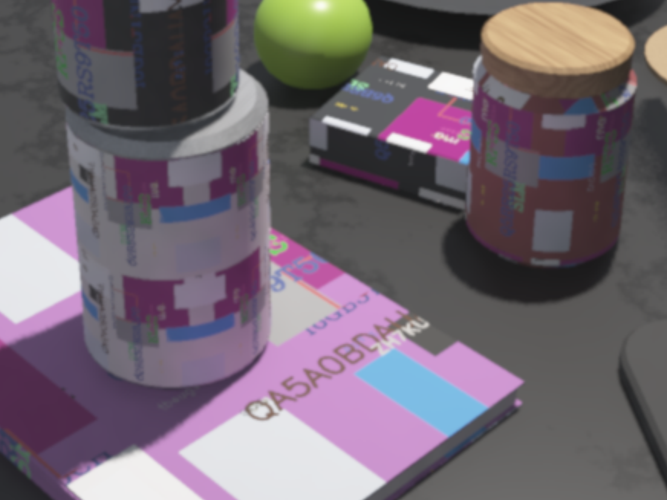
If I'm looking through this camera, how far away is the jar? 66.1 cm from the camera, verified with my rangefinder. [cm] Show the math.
Distance = 66.1 cm, as given
There's nothing to calculate: the depth is 66.1 cm.
